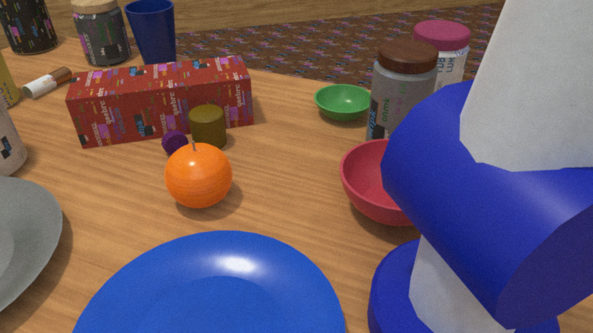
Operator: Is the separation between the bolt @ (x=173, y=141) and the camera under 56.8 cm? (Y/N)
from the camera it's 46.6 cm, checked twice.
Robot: Y
